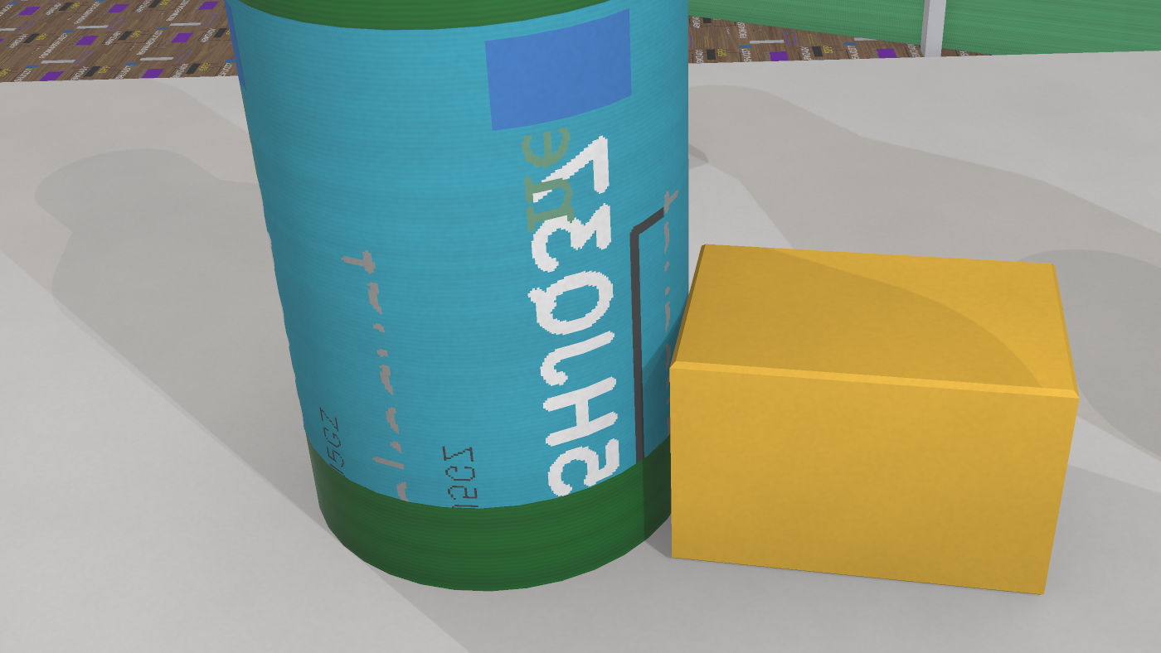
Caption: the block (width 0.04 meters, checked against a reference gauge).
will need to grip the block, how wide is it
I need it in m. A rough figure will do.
0.04 meters
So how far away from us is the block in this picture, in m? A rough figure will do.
around 0.14 meters
